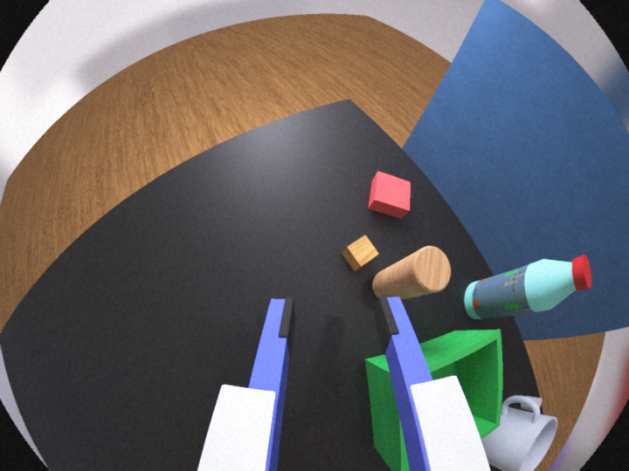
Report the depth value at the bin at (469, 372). about 17.1 centimetres
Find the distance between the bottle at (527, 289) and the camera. about 13.4 centimetres
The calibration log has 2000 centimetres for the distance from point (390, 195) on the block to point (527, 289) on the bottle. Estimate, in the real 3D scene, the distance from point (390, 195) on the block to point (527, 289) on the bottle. Roughly 18.3 centimetres. The 2000 centimetres figure must have the wrong number or unit.
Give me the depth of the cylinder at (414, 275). about 14.2 centimetres
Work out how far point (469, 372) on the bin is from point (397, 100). about 233.5 centimetres
